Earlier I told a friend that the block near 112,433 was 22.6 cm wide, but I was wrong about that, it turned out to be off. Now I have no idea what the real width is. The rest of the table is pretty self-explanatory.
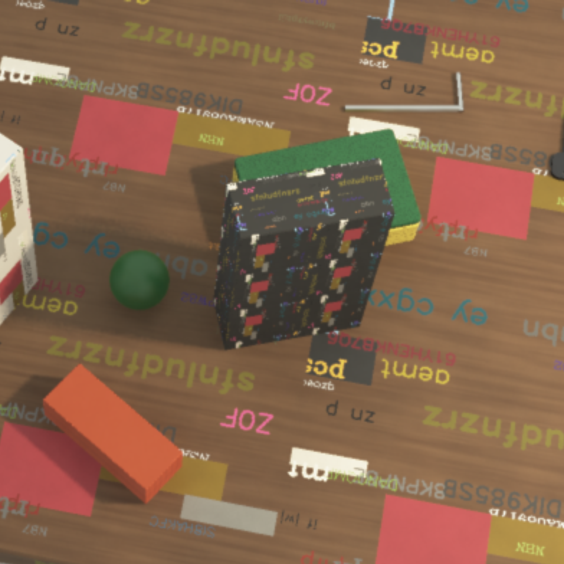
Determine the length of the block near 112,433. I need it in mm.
Looks like 93 mm.

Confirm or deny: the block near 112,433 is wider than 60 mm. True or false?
False

